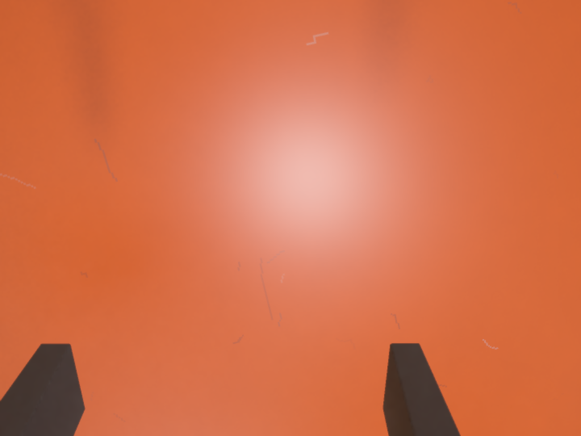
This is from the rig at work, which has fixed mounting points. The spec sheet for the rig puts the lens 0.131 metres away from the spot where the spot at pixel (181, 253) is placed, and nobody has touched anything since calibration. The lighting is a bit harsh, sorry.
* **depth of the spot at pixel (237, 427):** 0.144 metres
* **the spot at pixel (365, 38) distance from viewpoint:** 0.125 metres
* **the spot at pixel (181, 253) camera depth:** 0.131 metres
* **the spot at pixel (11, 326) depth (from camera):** 0.129 metres
